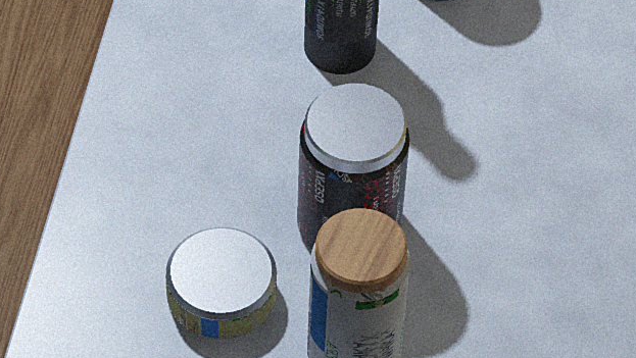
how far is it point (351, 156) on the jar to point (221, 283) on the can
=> It comes to 0.15 m.
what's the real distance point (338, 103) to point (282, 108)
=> About 0.17 m apart.
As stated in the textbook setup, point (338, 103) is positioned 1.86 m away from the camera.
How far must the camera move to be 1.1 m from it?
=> Going by the figure you gave, it's 0.76 m.
